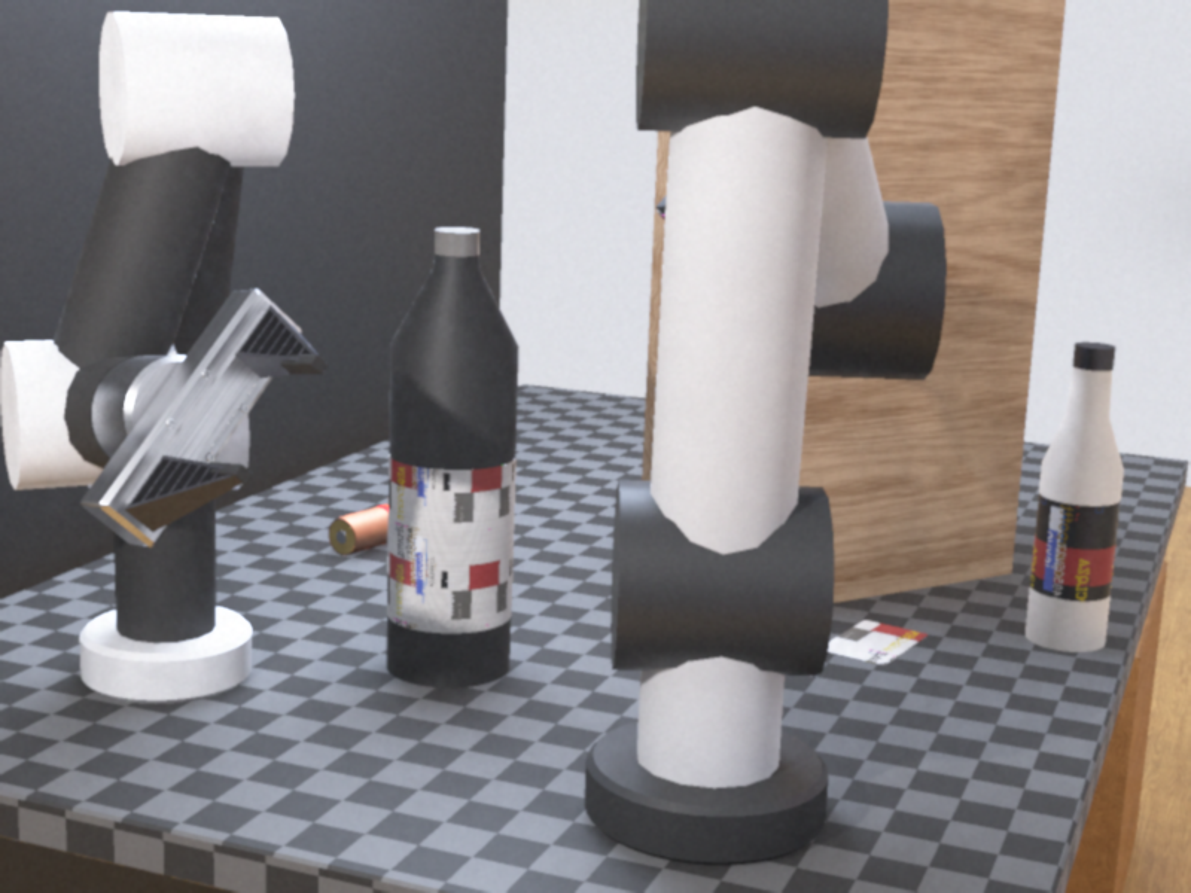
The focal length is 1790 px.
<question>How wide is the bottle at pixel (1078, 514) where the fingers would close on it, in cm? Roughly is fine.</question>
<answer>approximately 6 cm</answer>
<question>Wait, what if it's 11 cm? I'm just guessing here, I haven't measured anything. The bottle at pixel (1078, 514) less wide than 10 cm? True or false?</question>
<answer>true</answer>
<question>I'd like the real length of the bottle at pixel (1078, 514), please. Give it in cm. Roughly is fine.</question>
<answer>approximately 23 cm</answer>
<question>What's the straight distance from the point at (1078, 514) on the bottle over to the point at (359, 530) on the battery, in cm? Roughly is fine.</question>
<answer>approximately 59 cm</answer>
